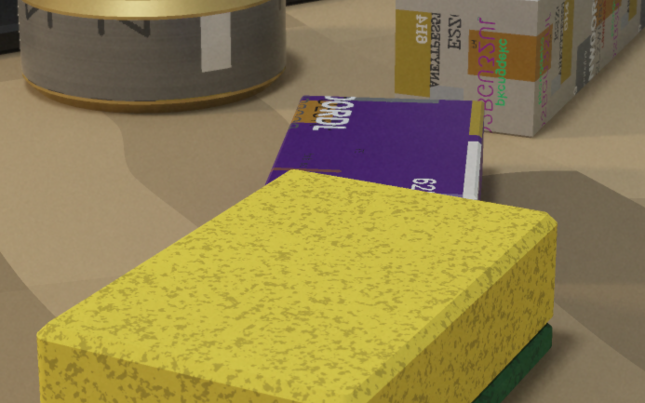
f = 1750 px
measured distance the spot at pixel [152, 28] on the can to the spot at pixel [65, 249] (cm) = 11
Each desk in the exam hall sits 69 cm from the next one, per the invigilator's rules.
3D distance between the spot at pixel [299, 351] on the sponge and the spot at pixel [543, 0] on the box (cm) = 22
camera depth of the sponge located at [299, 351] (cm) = 30
